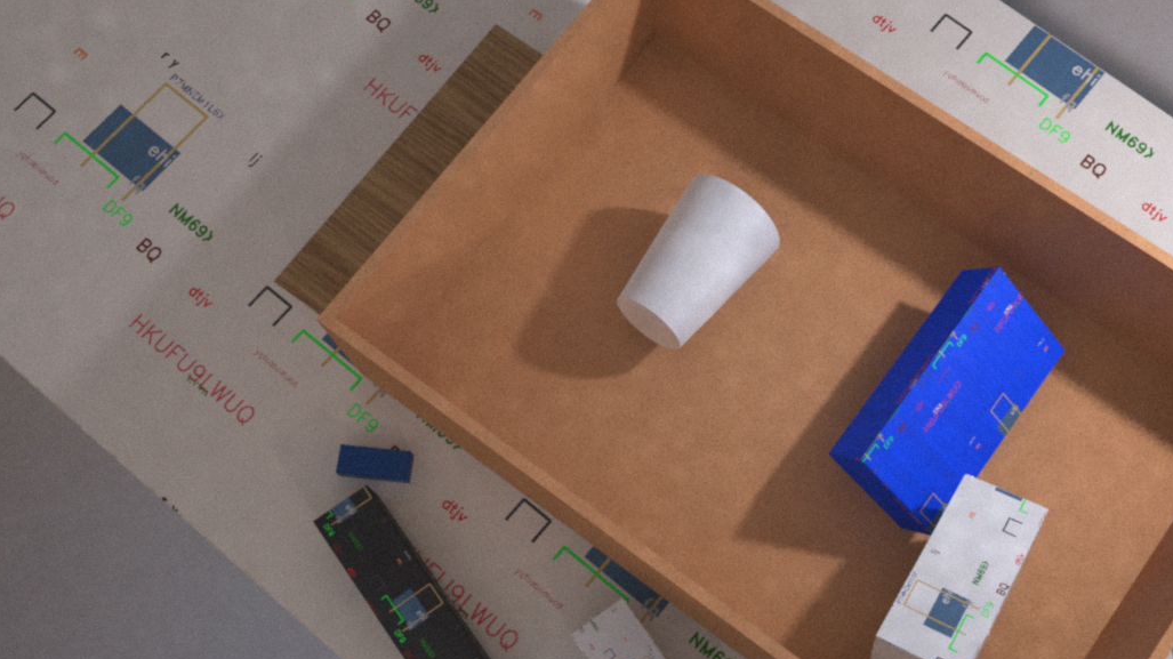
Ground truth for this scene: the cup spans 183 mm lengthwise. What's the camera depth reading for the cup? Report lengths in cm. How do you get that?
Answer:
Actual size ≈ 18.3 cm (as stated)
Endpoints: (634, 326), (749, 196)
Size in pixels = √((749 − 634)² + (326 − 196)²) = 174 px
Focal length ≈ 1060 px
Depth = focal length × actual size ÷ size in pixels = 1060 × 18.3 ÷ 174 = 111.5 cm
